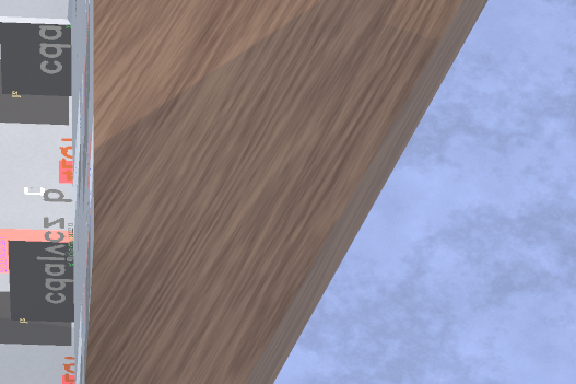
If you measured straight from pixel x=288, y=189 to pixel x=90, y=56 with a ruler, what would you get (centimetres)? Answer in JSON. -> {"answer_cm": 11.2}
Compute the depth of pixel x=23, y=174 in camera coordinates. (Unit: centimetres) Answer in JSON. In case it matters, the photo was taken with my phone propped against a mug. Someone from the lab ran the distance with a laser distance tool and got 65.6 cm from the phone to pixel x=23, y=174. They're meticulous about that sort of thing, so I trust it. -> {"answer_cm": 65.6}
